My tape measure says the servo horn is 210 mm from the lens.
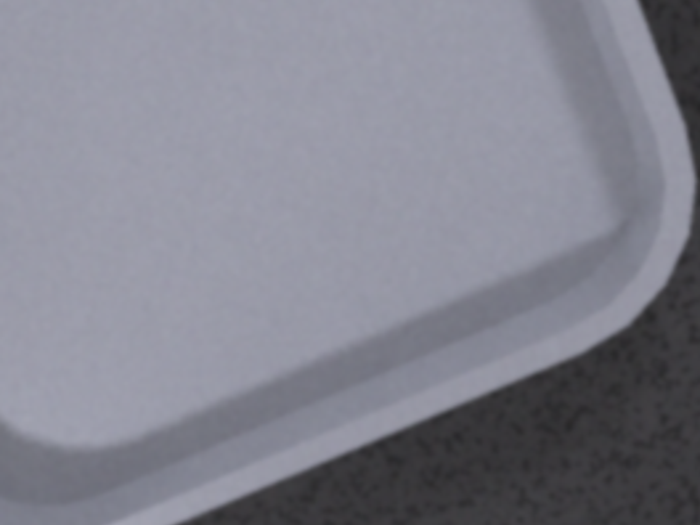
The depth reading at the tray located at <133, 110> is 211 mm.
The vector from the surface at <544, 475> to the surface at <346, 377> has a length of 57 mm.
